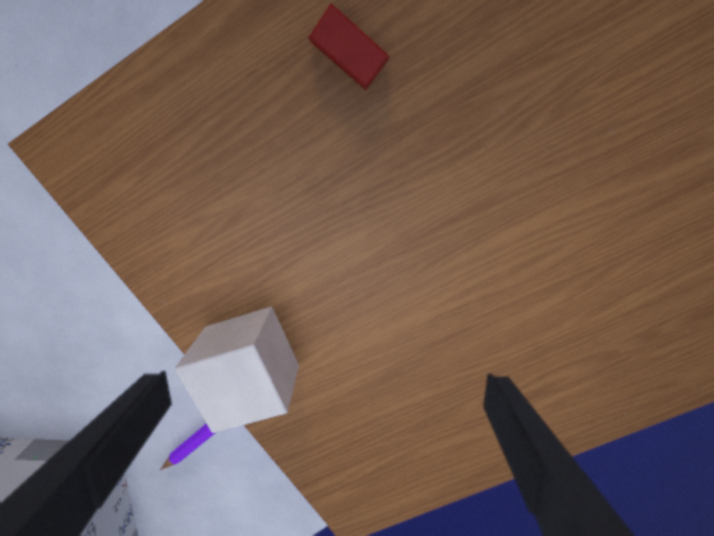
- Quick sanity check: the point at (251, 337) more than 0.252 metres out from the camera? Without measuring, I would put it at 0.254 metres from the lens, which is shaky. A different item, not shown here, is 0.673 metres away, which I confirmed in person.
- no
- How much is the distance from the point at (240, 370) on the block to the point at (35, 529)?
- 0.139 metres
